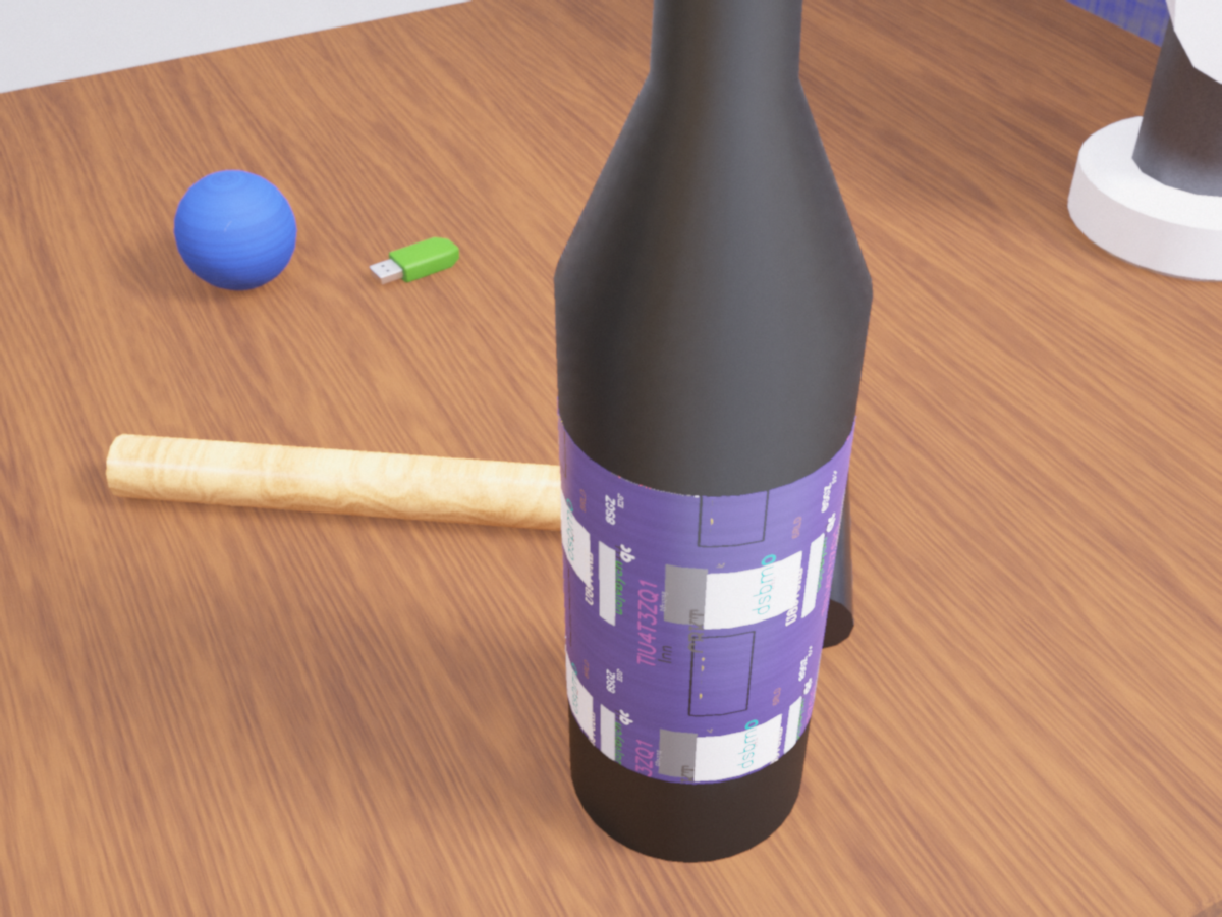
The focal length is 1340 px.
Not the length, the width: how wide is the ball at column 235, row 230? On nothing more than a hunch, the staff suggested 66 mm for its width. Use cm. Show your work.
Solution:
Distance ≈ 63.0 cm
Edges: (174, 230), (295, 230)
Size in the image = 295 - 174 = 121 px
Physical size = distance · size in the image / focal length = 63.0 · 121 / 1340 = 5.7 cm
